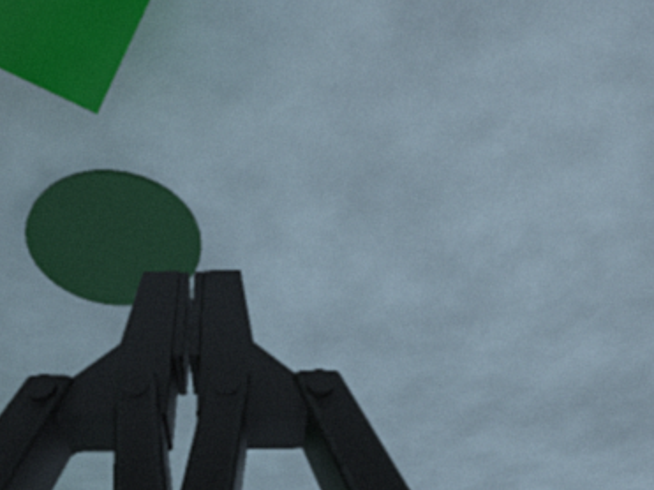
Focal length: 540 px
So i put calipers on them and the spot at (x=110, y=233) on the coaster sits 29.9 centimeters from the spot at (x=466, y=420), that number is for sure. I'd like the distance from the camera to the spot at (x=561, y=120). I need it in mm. roughly 265 mm
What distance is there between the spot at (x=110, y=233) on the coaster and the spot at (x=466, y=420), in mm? 299 mm
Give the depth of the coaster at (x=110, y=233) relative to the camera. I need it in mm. roughly 260 mm
